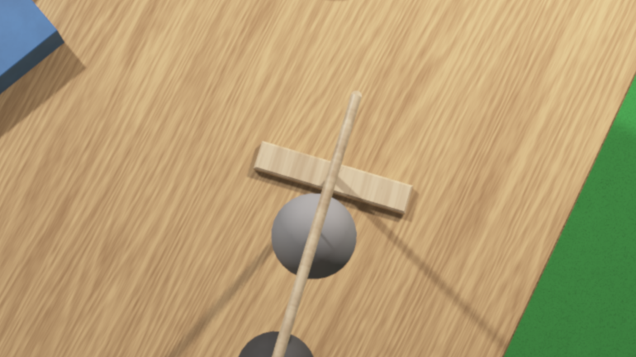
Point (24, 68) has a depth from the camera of 128.3 cm.
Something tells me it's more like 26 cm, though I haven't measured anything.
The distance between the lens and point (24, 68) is 128.3 cm.
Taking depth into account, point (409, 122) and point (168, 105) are 25 cm apart.
